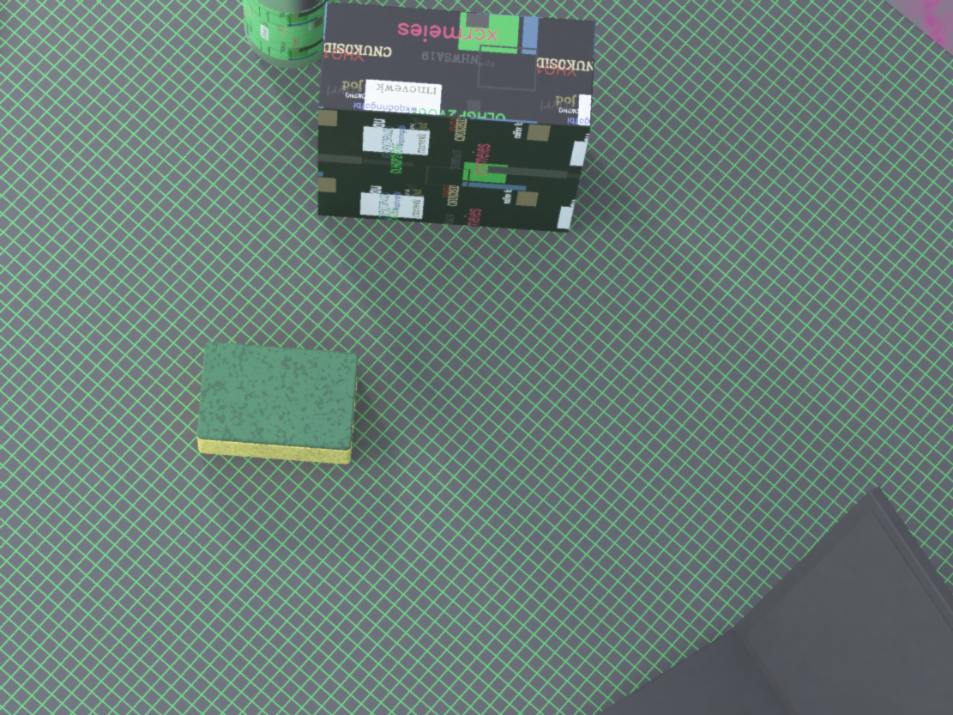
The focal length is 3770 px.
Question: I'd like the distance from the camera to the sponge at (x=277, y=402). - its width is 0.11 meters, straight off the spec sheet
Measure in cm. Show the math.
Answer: Actual size = 11.0 cm (as stated)
Edges: (200, 396), (354, 408)
Size in pixels = √((354 - 200)² + (408 - 396)²) = 154 px
Distance = focal length × actual size / size in pixels = 3770 × 11.0 / 154 = 269.3 cm
